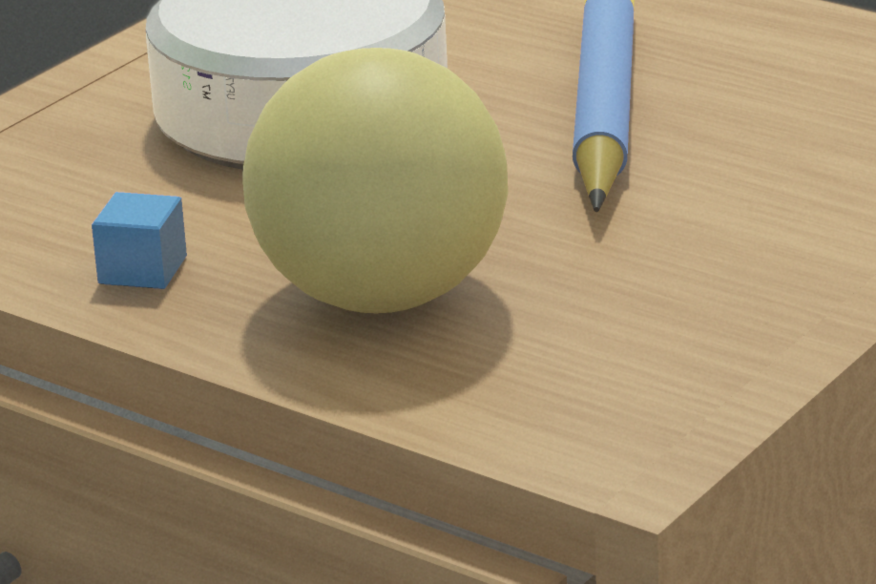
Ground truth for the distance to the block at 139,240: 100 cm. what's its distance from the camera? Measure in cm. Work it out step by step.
Depth = 100.0 cm (as stated)
There's nothing to calculate: the depth is 100.0 cm.
